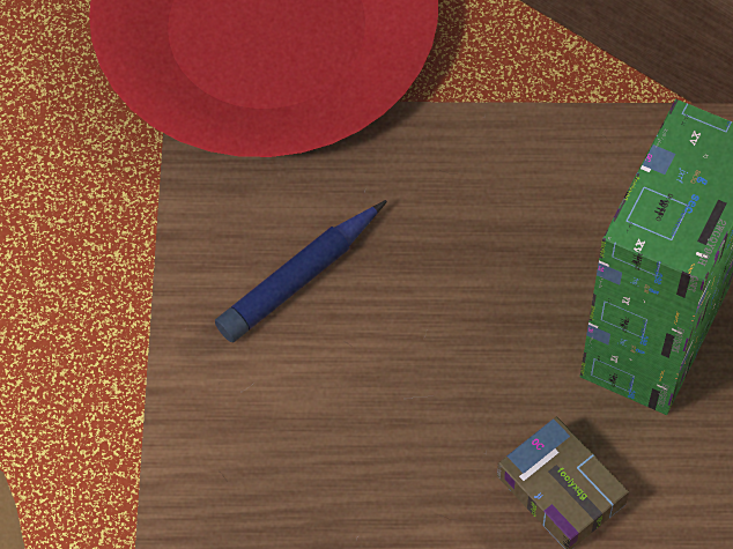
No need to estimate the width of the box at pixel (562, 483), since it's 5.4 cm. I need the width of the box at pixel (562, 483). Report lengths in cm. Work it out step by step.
Actual size ≈ 5.4 cm (as stated)
No estimate is needed, so the answer is 5.4 cm.
